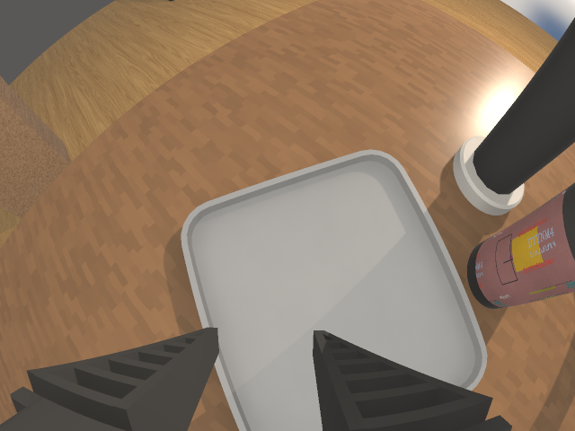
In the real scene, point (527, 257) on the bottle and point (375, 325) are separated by 12.9 cm, point to point.
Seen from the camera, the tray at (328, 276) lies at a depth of 22.3 cm.
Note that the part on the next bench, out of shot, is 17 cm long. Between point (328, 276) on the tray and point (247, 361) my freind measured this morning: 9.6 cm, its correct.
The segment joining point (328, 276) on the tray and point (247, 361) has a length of 9.6 cm.
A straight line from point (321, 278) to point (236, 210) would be 9.6 cm long.
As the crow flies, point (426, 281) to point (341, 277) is 7.6 cm.
